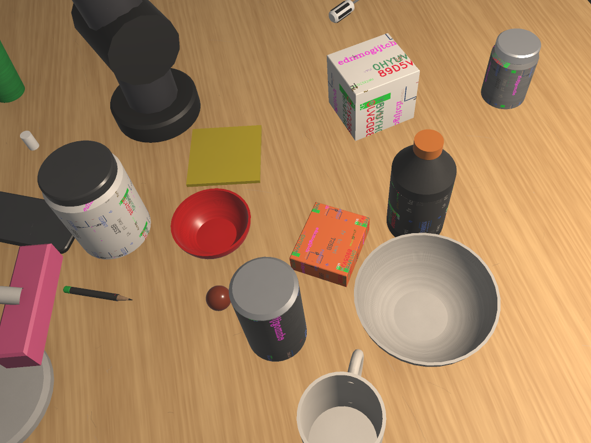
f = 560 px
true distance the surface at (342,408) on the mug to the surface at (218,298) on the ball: 17.8 cm
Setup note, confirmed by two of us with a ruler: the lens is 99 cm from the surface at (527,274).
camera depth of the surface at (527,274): 99 cm
